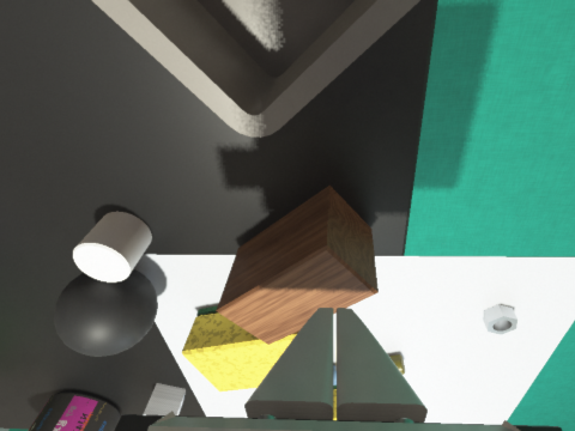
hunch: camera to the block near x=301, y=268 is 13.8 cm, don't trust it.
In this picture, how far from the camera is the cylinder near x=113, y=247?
About 19.7 cm
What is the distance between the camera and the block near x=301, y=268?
About 15.6 cm
